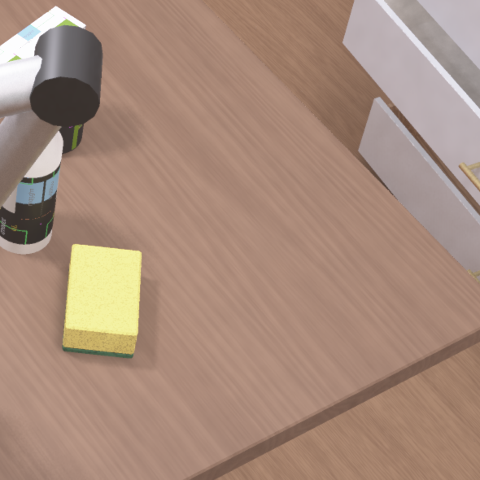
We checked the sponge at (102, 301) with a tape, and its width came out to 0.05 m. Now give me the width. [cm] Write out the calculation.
Real size ≈ 5.0 cm (given)
No estimate is needed, so the answer is 5.0 cm.
